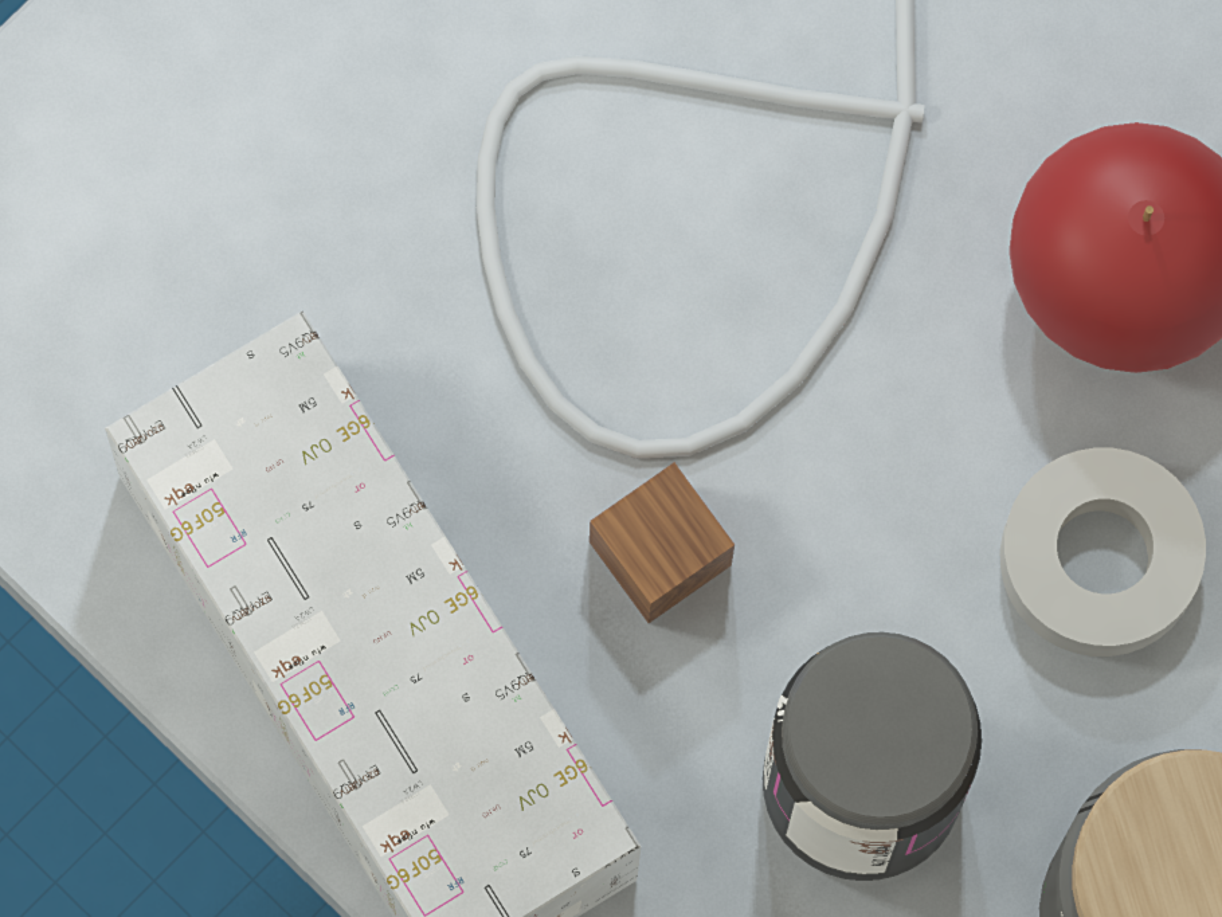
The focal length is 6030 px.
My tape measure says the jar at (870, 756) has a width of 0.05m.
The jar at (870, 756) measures 0.05m across.
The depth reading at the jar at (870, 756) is 1.45m.
